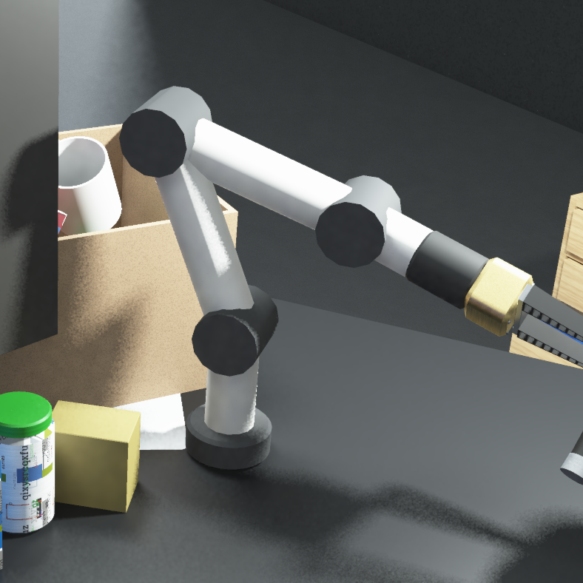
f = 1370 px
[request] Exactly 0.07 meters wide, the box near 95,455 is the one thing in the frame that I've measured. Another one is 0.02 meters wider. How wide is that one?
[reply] 0.09 meters
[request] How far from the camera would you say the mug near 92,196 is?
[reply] 1.26 meters
